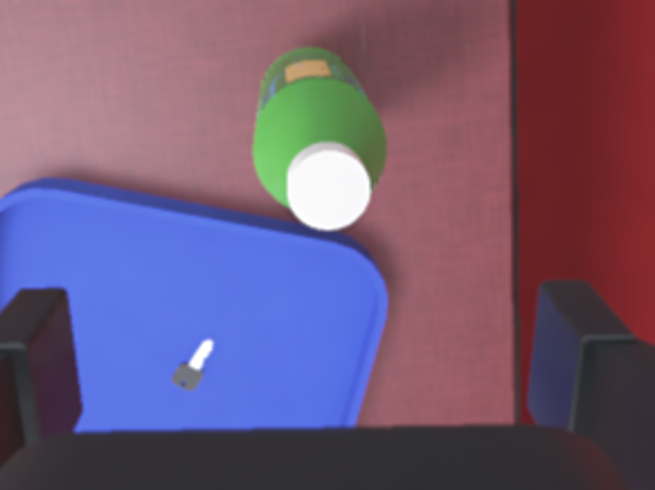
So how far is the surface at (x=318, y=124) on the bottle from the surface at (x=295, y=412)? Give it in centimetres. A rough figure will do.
approximately 28cm
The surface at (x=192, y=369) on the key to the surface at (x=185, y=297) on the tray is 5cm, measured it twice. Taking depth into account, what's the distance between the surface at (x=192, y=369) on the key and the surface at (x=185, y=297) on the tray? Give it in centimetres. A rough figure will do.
5cm
